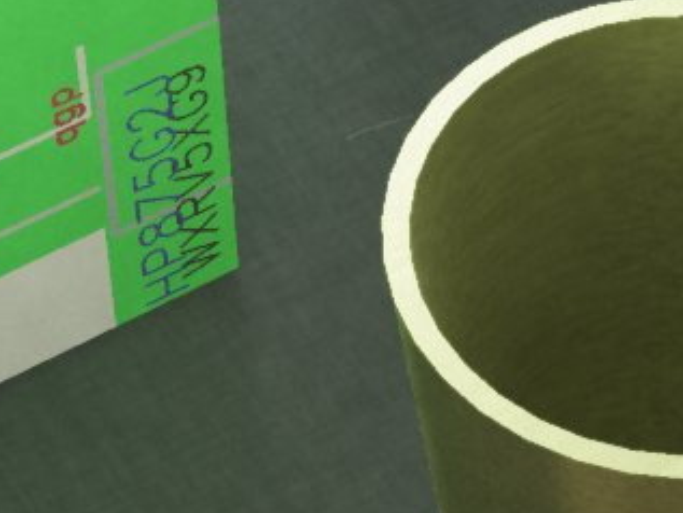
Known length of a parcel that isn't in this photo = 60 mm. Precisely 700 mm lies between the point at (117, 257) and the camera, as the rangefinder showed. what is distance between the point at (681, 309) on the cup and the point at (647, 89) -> about 43 mm
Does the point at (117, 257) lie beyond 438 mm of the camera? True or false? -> true
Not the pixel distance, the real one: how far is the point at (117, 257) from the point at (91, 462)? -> about 31 mm
